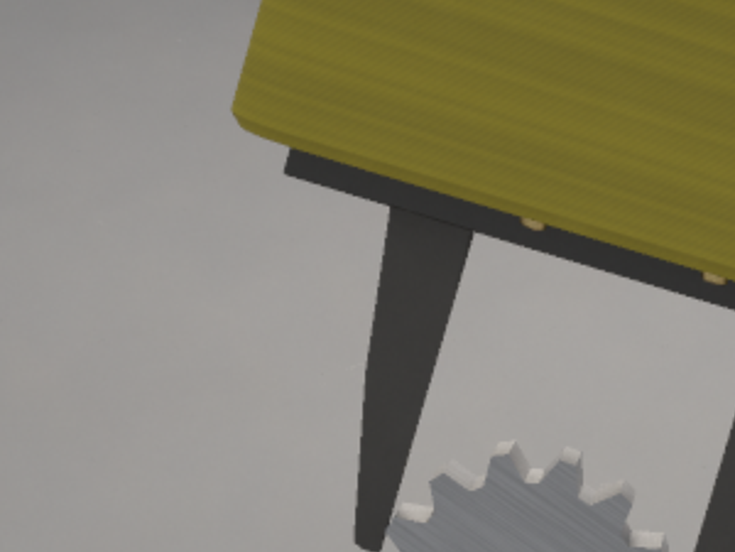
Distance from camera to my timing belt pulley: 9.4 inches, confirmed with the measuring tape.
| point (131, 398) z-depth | 31.8 inches |
